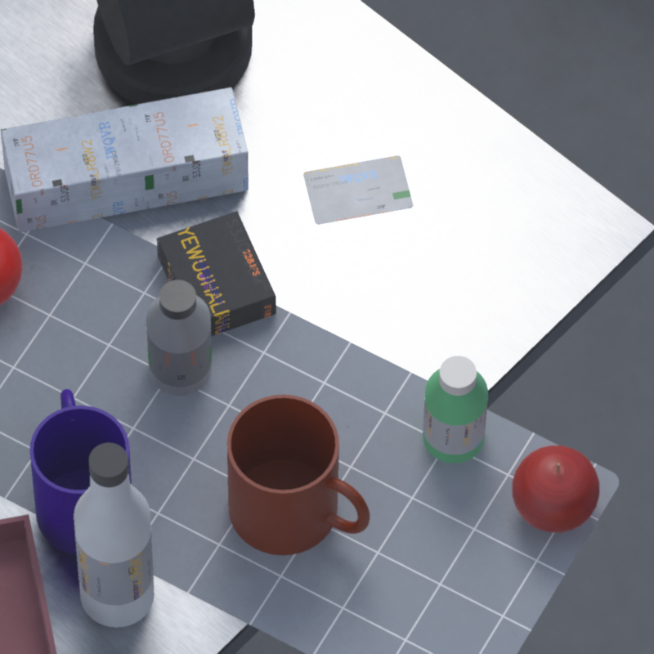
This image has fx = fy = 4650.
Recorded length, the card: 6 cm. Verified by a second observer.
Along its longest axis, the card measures 6 cm.
